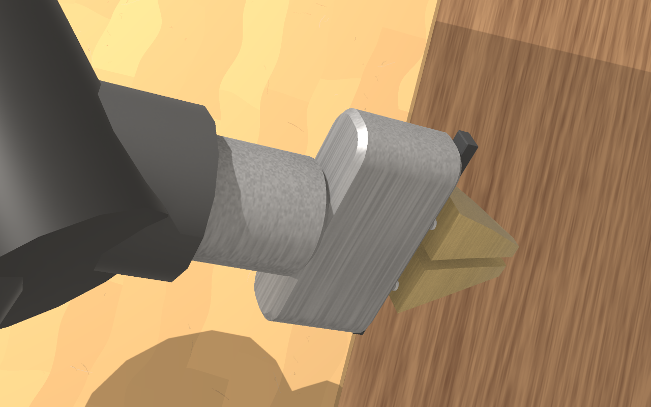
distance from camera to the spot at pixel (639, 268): 142.8 cm
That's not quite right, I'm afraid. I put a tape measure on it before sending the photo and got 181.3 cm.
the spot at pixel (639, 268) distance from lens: 181.3 cm
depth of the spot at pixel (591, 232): 182.9 cm
